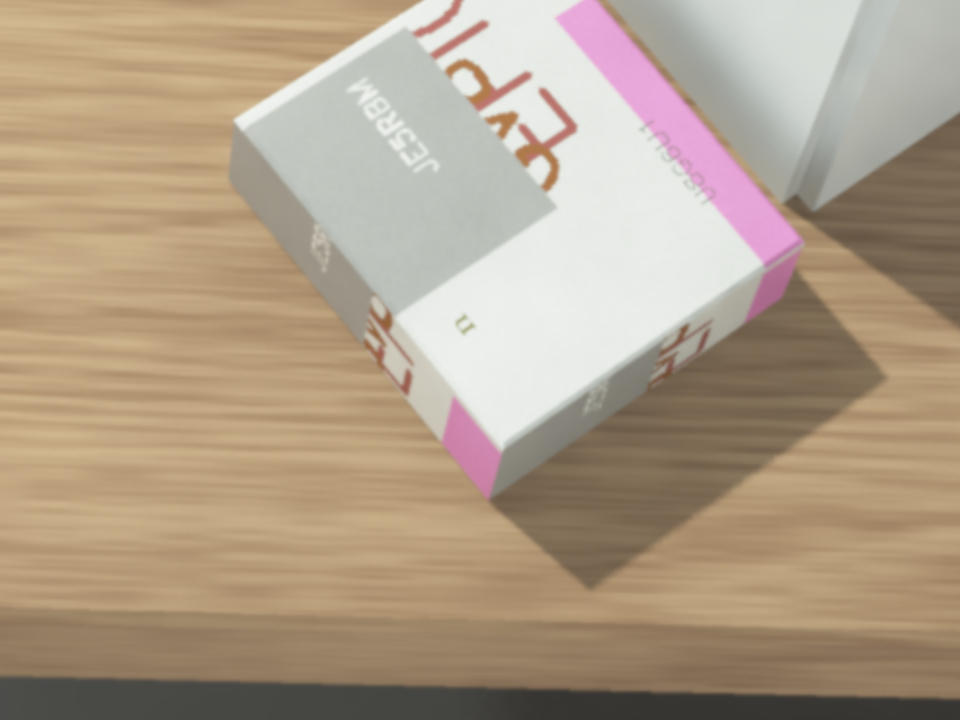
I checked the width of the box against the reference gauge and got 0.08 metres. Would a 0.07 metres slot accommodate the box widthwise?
No
